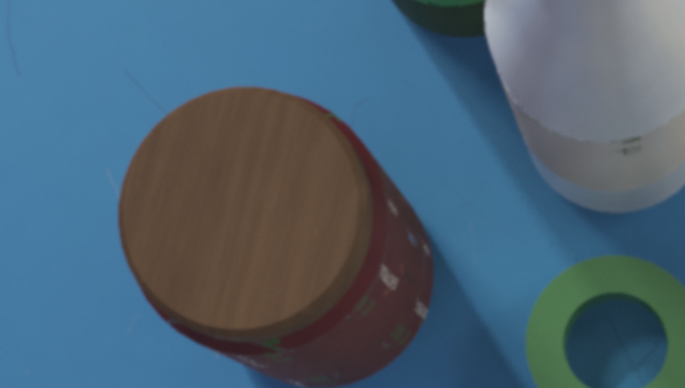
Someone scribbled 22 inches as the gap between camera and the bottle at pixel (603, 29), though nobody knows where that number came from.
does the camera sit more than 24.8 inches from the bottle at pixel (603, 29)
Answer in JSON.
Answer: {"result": false}
